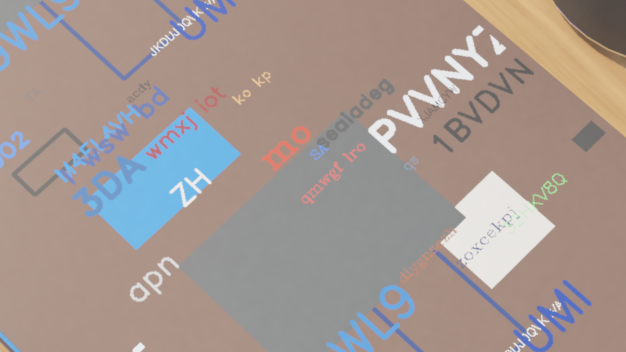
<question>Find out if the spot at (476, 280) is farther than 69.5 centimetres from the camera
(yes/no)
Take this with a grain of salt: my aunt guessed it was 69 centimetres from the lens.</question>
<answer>no</answer>
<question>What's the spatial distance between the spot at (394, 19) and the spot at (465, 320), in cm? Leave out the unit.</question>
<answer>8.8</answer>
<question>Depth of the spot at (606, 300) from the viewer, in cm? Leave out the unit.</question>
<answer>50.9</answer>
